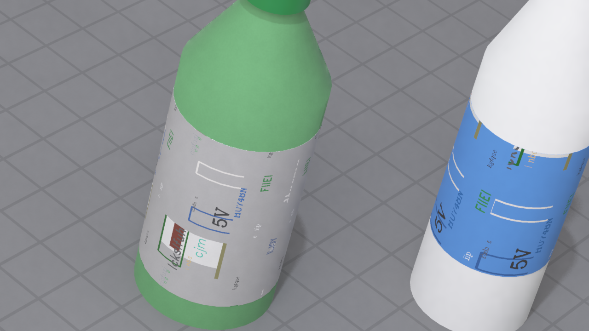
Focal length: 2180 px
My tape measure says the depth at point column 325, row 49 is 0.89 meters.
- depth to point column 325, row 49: 0.89 meters
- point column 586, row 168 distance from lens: 0.865 meters
